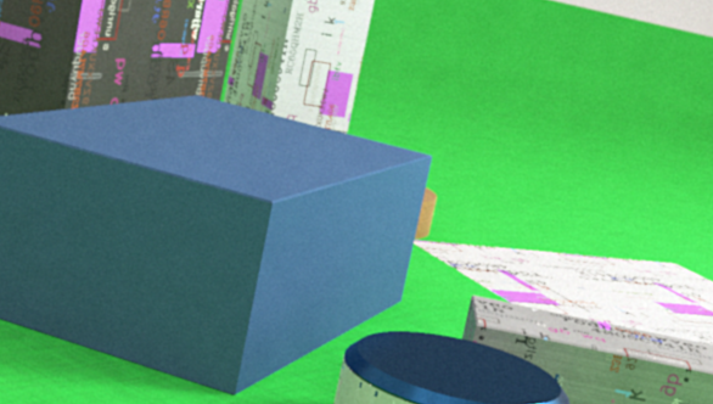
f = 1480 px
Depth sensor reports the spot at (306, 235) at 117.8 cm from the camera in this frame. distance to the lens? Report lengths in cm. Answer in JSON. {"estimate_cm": 117.8}
